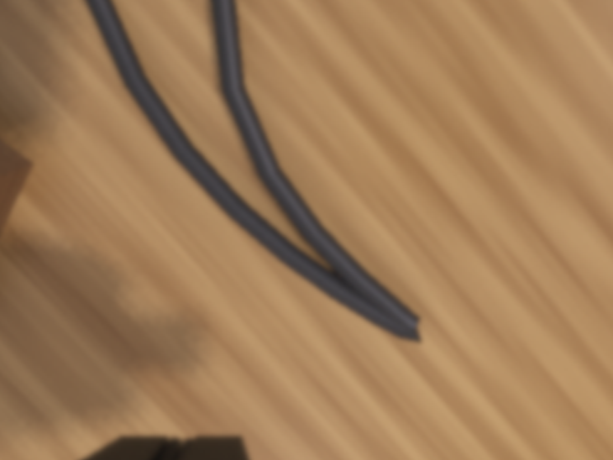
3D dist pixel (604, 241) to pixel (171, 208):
0.093 meters.
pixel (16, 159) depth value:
0.161 meters.
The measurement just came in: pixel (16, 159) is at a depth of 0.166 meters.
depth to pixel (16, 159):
0.166 meters.
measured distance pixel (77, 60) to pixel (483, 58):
0.087 meters.
